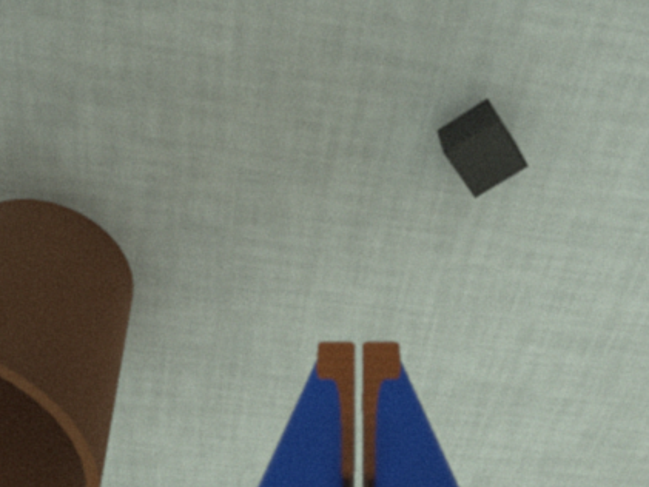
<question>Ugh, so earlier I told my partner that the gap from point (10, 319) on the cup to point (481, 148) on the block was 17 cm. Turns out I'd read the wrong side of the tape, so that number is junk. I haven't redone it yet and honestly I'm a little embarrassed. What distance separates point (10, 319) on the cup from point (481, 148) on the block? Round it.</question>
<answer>~12 cm</answer>
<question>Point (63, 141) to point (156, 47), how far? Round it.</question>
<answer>~4 cm</answer>
